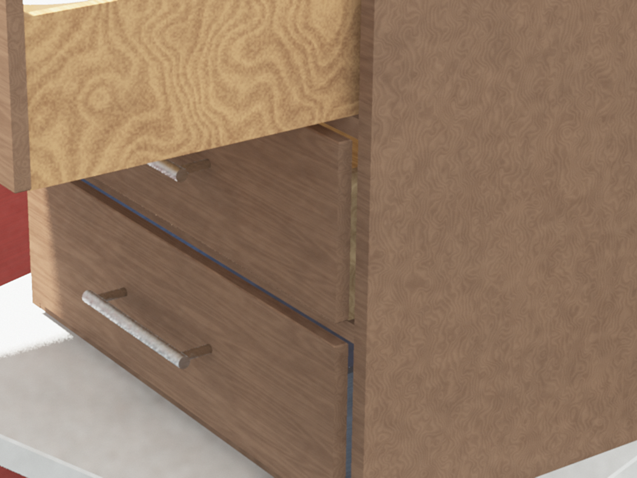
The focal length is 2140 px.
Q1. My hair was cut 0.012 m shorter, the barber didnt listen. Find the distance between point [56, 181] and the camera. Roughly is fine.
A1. 1.4 m

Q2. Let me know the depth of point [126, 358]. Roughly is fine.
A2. 1.8 m

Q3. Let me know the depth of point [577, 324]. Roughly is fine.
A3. 1.7 m

